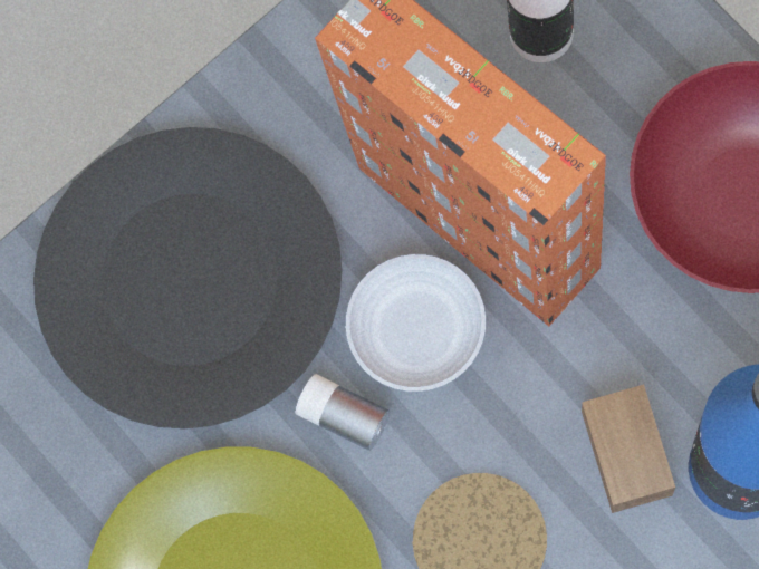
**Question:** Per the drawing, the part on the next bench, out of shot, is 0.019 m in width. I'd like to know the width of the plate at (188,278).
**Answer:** 0.23 m

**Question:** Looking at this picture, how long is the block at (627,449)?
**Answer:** 0.08 m

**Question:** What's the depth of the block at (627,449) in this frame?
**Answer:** 1.5 m

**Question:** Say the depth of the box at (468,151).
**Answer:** 1.3 m

